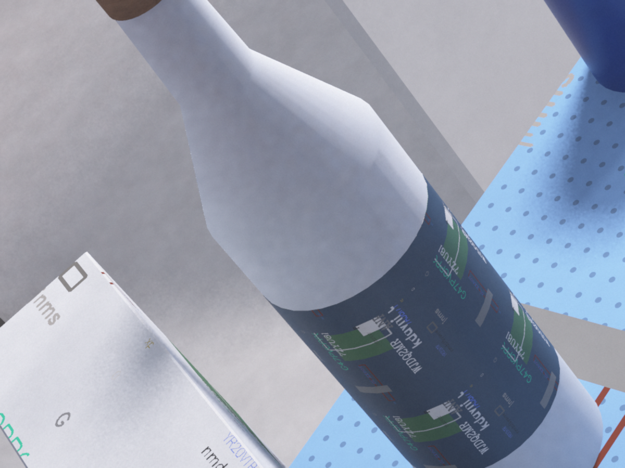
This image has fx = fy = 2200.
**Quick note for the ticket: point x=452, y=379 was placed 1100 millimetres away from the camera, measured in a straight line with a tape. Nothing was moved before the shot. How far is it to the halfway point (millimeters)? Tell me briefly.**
It works out to 550 millimetres.

